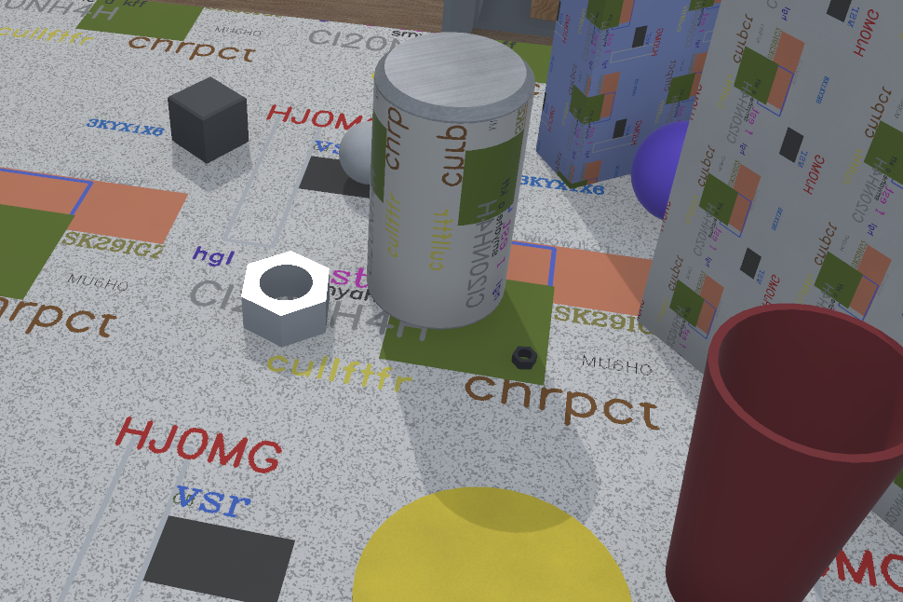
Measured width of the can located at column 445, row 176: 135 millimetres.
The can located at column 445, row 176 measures 135 millimetres across.
